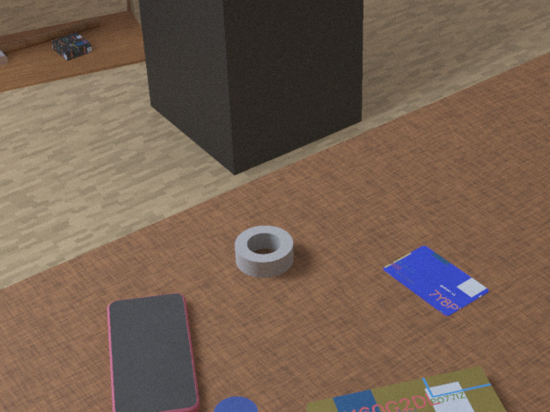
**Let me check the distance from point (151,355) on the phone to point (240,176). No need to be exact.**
approx. 1.62 m

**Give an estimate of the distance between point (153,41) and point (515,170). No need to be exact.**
approx. 1.62 m

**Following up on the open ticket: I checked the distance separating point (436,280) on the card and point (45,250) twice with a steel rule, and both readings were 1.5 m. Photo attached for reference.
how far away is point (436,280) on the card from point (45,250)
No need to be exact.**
1.5 m

